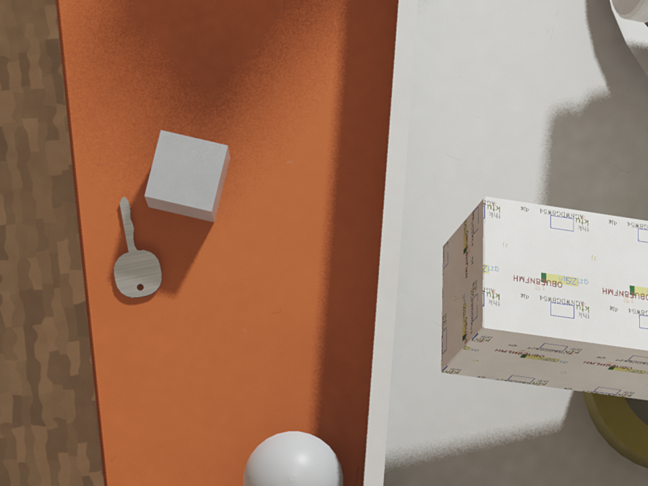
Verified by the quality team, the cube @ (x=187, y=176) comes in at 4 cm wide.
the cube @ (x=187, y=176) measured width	4 cm.
